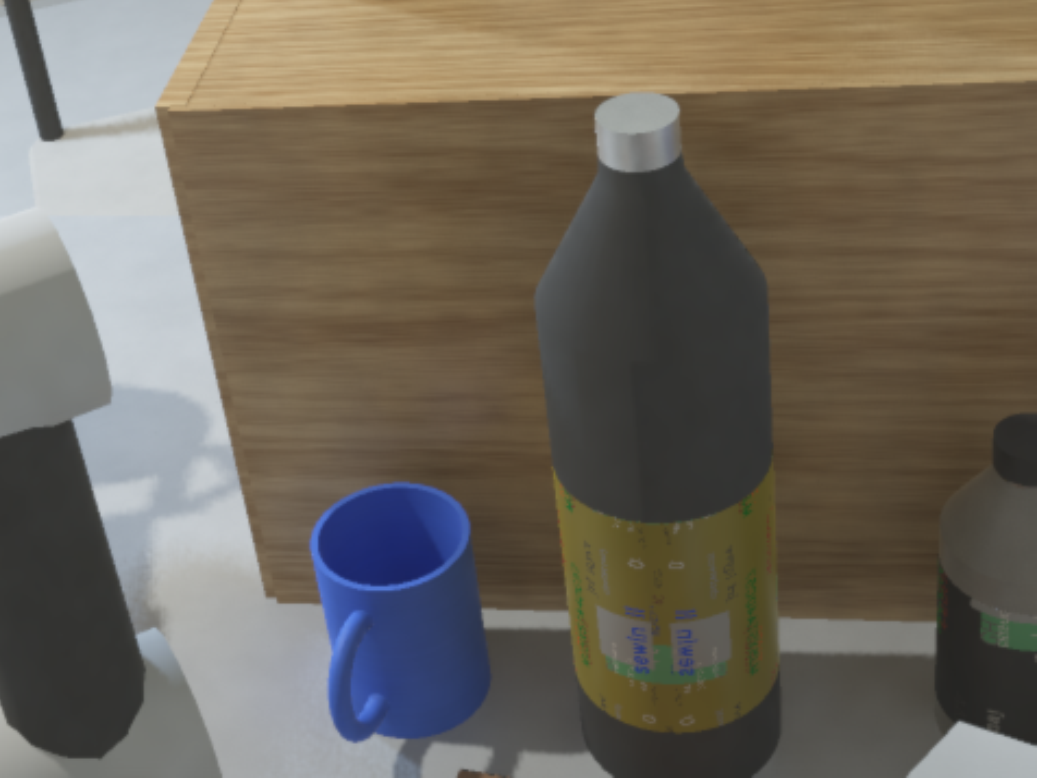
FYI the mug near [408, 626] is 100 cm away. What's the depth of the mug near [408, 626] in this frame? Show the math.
Distance ~ 100.0 cm (as stated)
So the depth is 100.0 cm.
